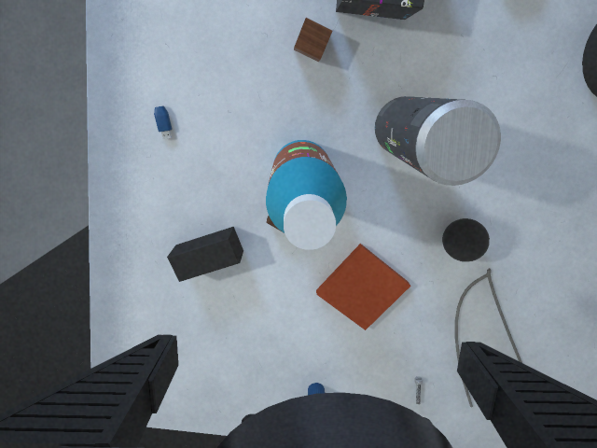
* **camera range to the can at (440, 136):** 0.235 m.
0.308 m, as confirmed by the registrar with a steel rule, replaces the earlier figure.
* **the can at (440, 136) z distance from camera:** 0.308 m.
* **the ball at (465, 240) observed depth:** 0.472 m.
